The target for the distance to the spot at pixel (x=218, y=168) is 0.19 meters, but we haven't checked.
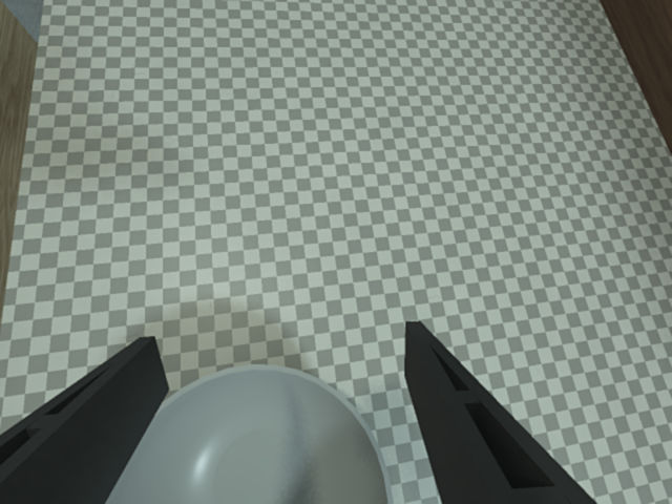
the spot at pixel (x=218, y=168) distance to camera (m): 0.28
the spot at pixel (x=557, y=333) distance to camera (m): 0.28
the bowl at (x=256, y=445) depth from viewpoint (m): 0.22
